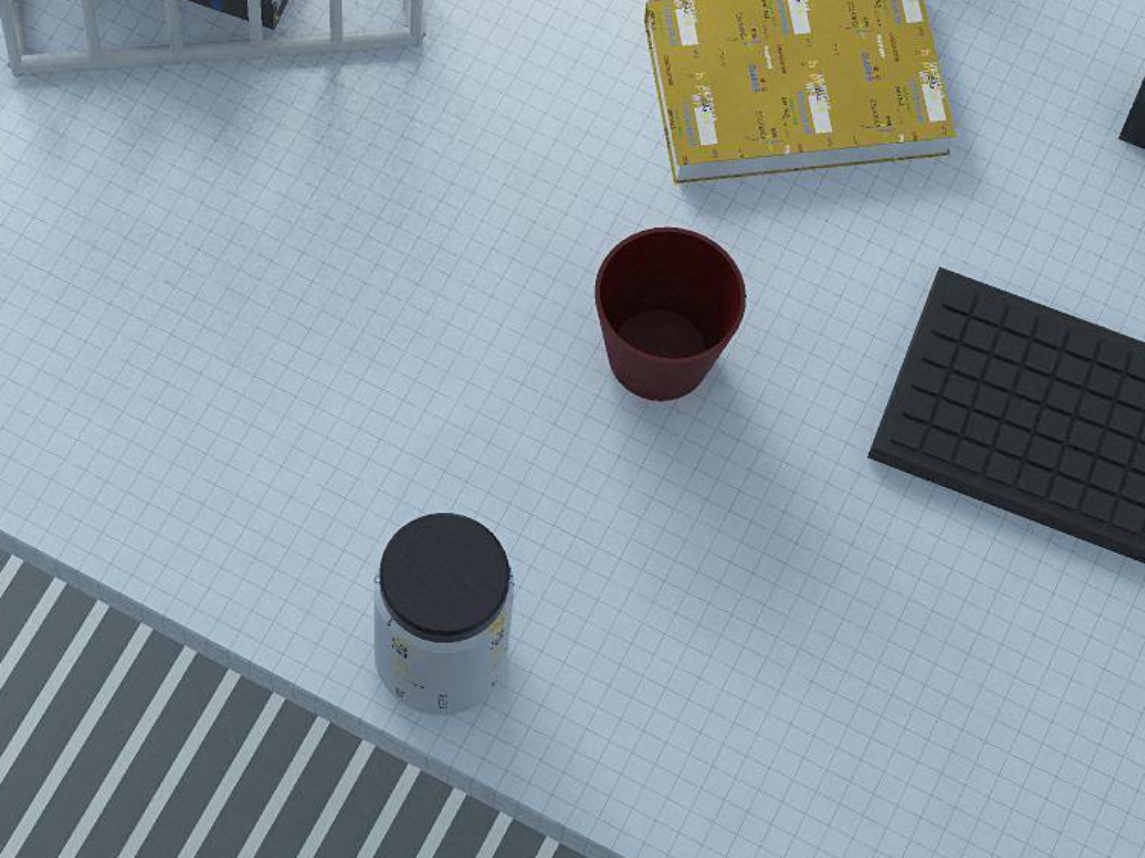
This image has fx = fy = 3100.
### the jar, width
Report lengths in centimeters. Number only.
7

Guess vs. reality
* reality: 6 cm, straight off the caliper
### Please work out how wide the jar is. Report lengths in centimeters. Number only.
6

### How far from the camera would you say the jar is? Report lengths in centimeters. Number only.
135

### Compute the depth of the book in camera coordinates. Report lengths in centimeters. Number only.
159

